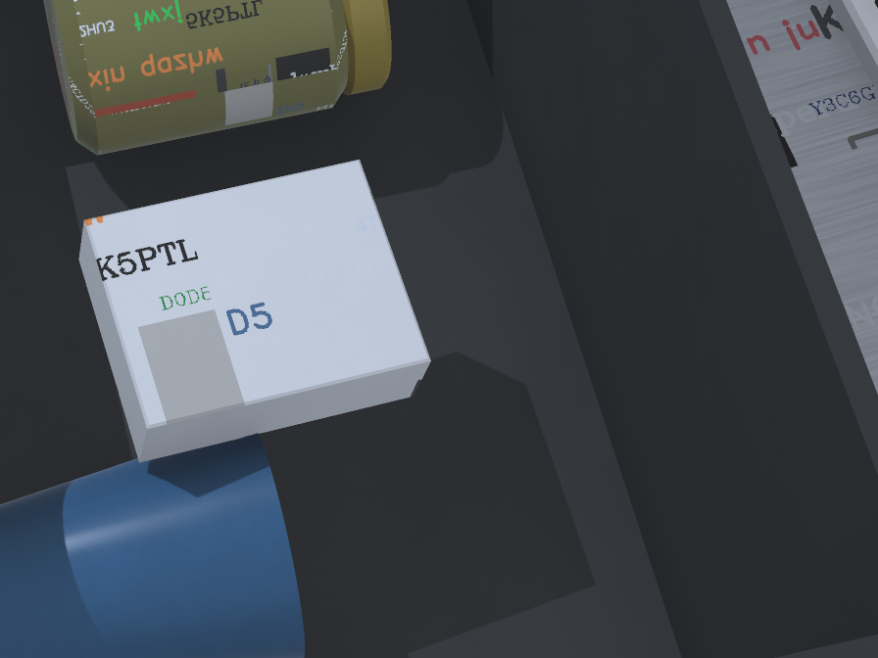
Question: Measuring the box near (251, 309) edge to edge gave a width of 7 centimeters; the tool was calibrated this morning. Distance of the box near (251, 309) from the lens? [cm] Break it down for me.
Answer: Actual size ≈ 7.0 cm (your figure)
Edge pixels: (104, 343), (399, 271)
Size in the image = √((399 - 104)² + (343 - 271)²) = 304 px
Focal length ≈ 2390 px
Depth = focal length · actual size / size in the image = 2390 · 7.0 / 304 = 55.0 cm
